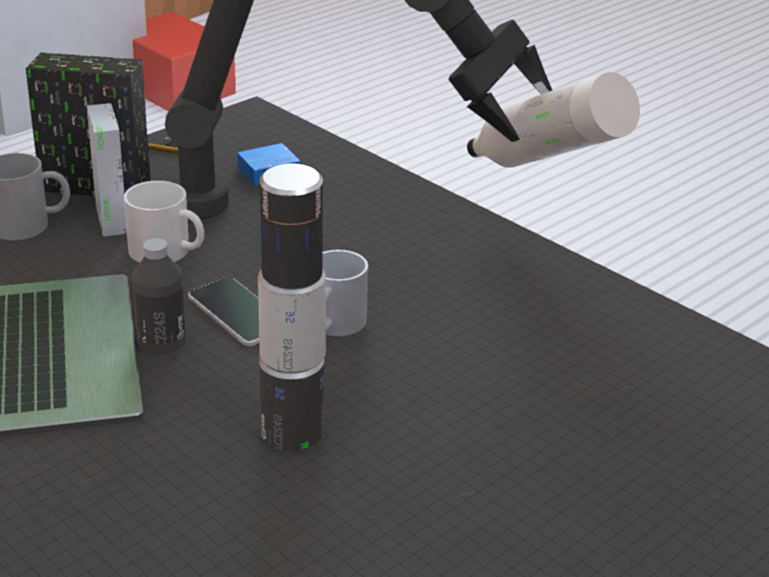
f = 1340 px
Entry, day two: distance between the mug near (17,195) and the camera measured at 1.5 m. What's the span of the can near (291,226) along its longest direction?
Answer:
0.1 m
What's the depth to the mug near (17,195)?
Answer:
1.5 m
